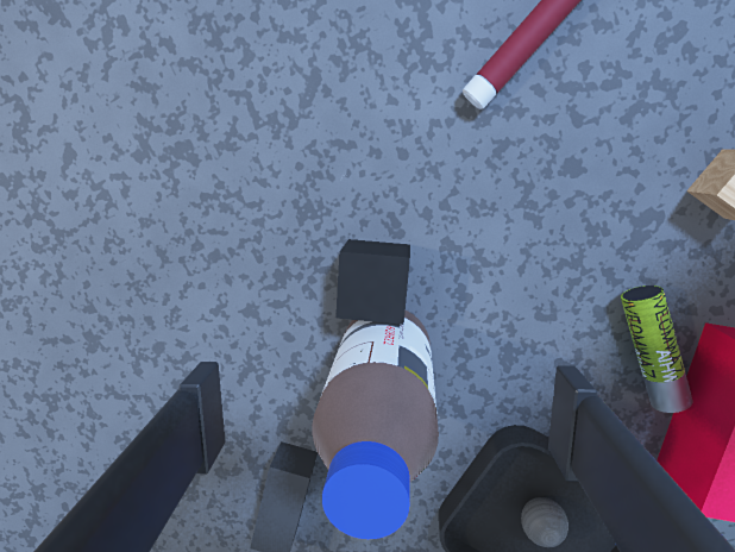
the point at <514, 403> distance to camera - 292mm
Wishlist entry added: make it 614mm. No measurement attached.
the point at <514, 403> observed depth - 292mm
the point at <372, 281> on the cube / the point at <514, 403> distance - 127mm
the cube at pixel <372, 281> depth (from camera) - 243mm
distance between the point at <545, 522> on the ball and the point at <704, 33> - 278mm
